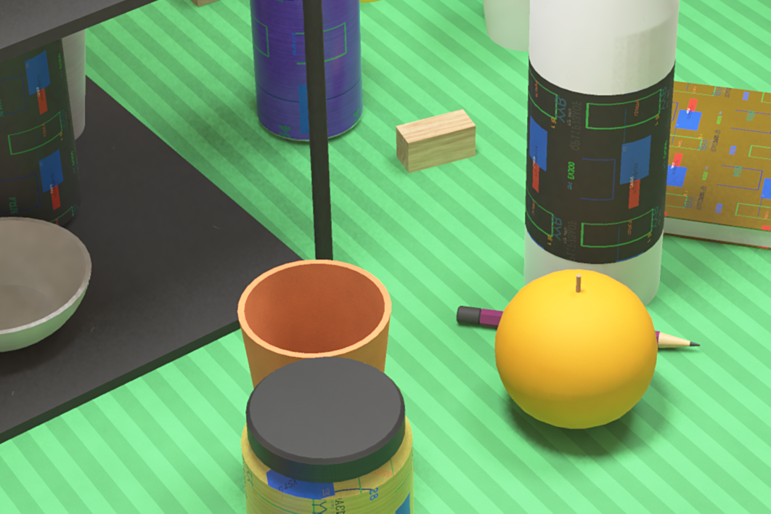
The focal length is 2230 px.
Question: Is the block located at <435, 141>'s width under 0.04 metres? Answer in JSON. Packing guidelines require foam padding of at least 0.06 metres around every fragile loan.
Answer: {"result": true}

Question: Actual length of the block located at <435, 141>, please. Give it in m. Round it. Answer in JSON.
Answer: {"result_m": 0.05}

